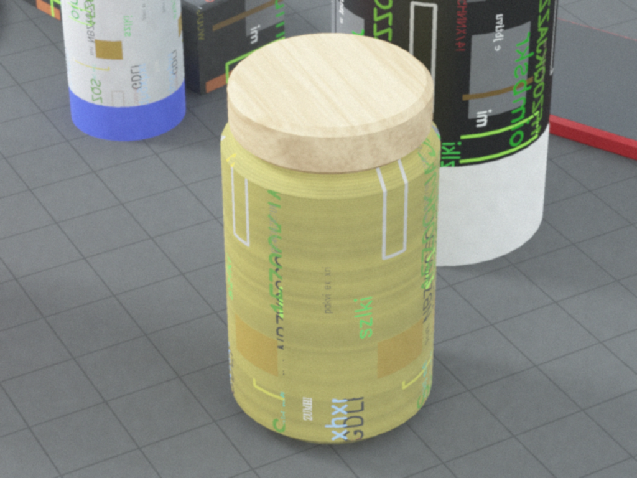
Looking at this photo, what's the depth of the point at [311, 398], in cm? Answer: 54.8
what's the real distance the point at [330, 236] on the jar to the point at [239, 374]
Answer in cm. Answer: 6.9
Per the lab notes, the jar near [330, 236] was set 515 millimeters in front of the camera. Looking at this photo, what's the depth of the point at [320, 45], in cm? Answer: 53.9
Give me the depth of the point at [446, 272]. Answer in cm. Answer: 63.9
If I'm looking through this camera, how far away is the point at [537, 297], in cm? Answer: 62.7
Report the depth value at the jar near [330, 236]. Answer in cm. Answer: 51.5
